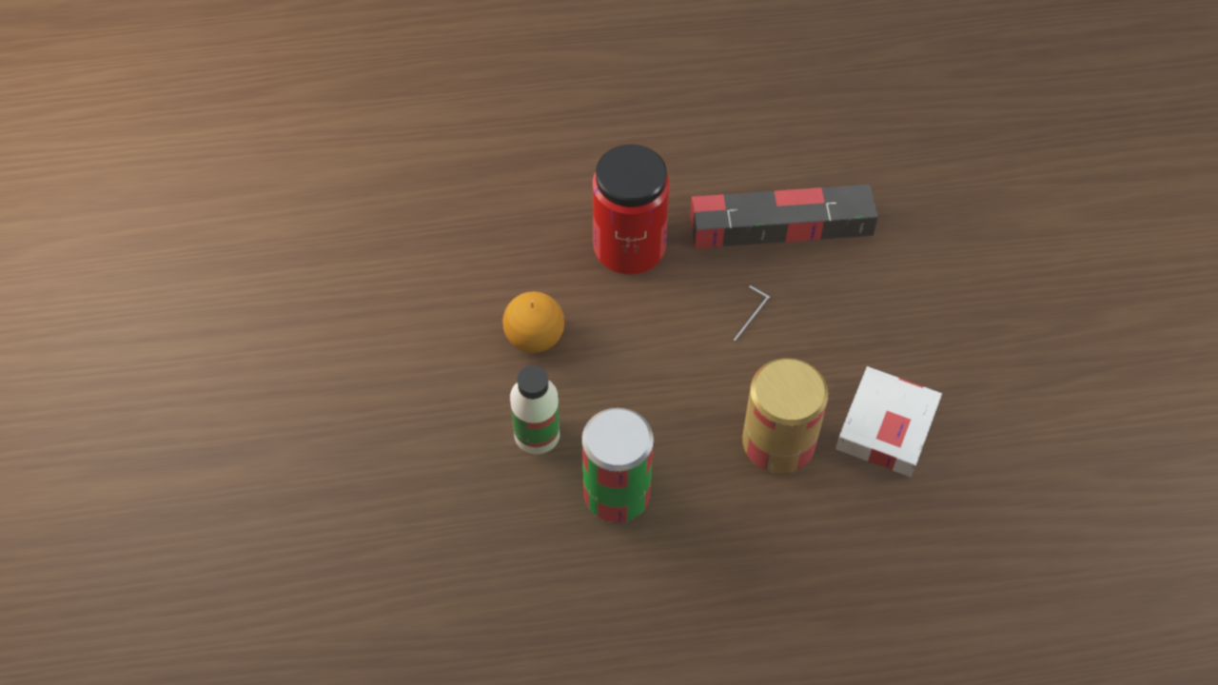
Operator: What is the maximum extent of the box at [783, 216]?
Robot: About 20 cm.
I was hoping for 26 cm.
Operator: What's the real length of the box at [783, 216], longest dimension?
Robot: About 20 cm.
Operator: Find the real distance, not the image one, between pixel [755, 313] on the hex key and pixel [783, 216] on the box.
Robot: About 11 cm.
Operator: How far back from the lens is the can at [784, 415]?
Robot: About 144 cm.
